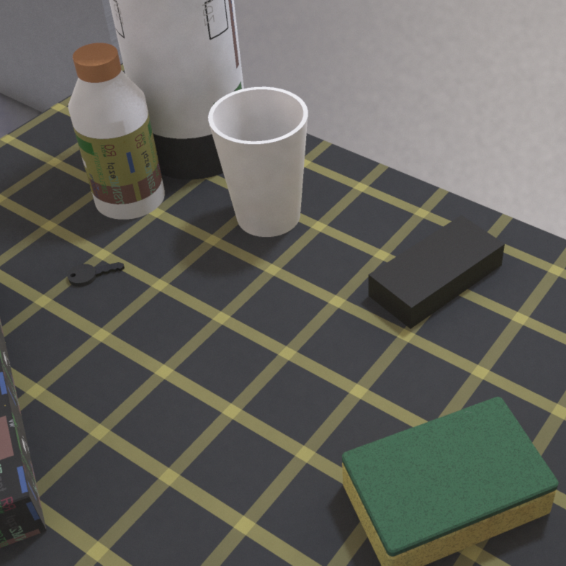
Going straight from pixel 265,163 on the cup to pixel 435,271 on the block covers 0.137 m.
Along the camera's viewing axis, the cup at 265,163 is 0.604 m out.
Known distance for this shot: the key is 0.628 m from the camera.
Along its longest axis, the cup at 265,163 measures 0.106 m.
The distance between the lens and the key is 0.628 m.
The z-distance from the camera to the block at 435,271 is 0.606 m.
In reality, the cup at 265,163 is 0.059 m wide.
